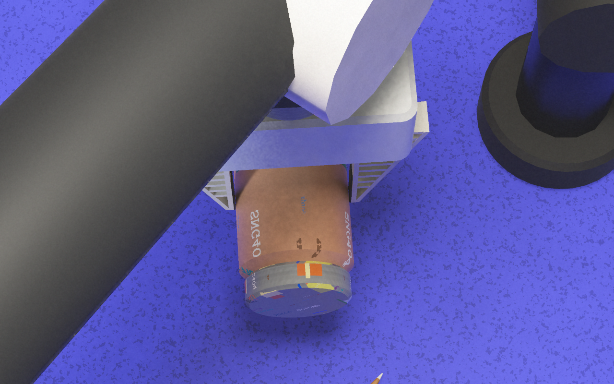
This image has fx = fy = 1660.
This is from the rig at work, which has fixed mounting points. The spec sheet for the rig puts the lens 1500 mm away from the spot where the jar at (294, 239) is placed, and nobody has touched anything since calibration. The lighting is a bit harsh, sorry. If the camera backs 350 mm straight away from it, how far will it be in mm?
1850
